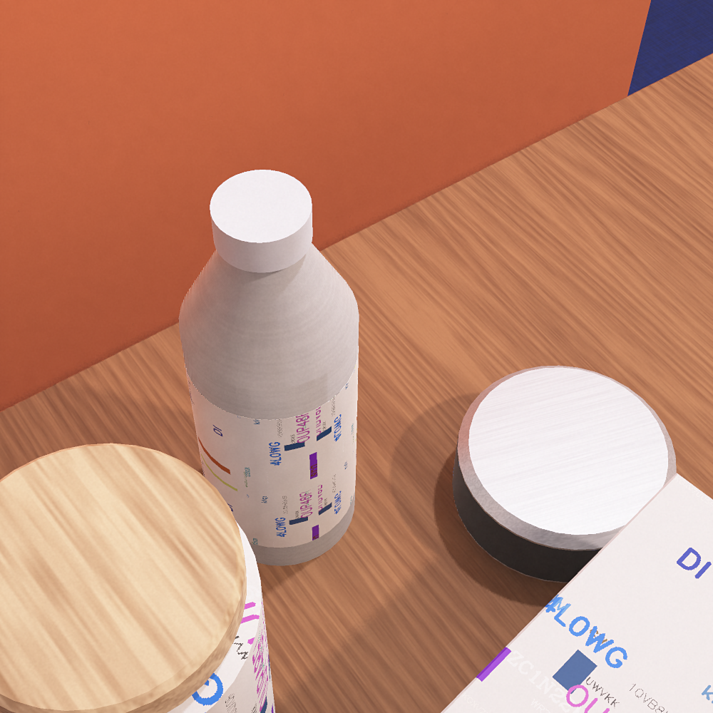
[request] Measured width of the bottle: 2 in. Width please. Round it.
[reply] 2 in
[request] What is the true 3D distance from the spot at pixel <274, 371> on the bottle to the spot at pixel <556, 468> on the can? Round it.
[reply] Straight line: 5 in.
